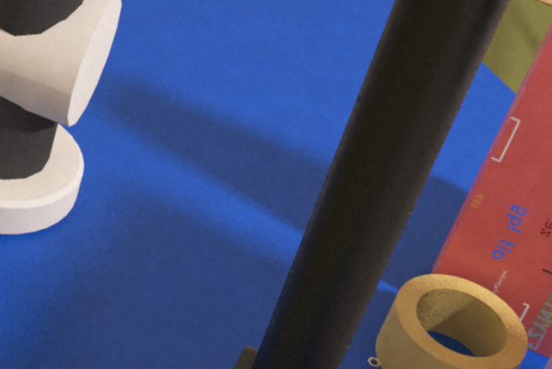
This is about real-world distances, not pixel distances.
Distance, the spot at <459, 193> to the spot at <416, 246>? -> Somewhere around 108 mm.
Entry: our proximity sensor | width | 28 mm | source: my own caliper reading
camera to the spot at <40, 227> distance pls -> Estimated at 1165 mm.
